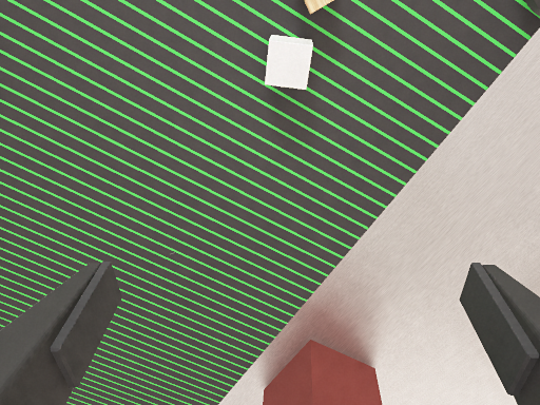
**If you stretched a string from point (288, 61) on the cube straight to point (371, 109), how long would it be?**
0.112 m.

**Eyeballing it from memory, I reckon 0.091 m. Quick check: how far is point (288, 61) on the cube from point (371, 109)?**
0.112 m.

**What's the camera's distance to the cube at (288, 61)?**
0.355 m.

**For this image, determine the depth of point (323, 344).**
1.918 m.

